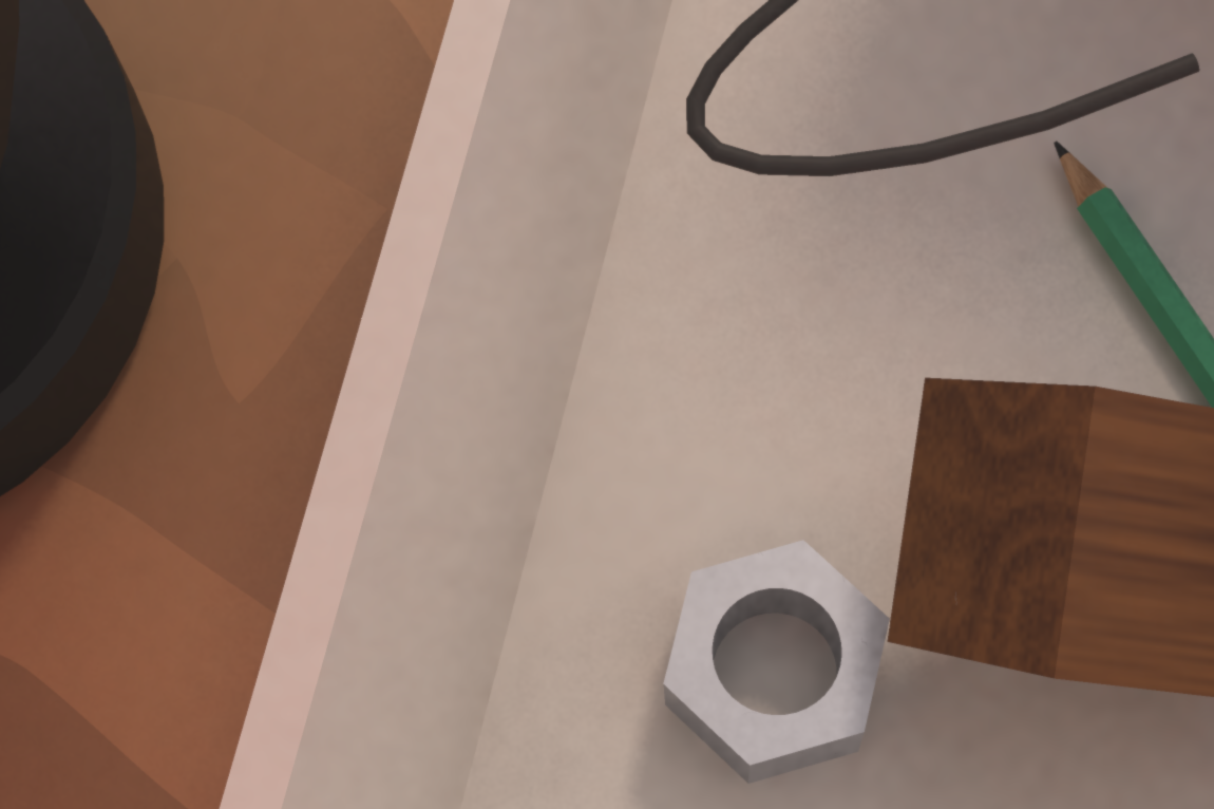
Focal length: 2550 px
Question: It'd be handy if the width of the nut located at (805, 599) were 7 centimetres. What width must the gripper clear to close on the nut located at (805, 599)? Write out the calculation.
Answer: Depth ~ 47.9 cm
Edge pixels: (676, 636), (873, 686)
Span in the image = sqrt((873 - 676)**2 + (686 - 636)**2) = 203 px
Actual span = depth * span in the image / focal length = 47.9 * 203 / 2550 = 3.8 cm
